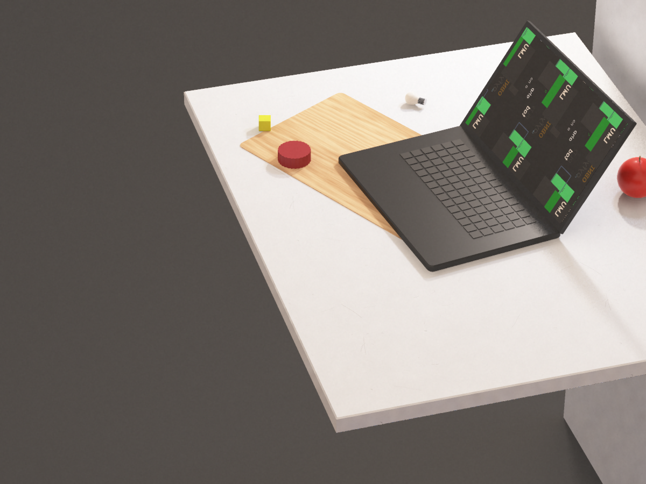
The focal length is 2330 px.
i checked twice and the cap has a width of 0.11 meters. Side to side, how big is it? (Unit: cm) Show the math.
Actual size = 11.0 cm (given)
No estimate is needed, so the answer is 11.0 cm.
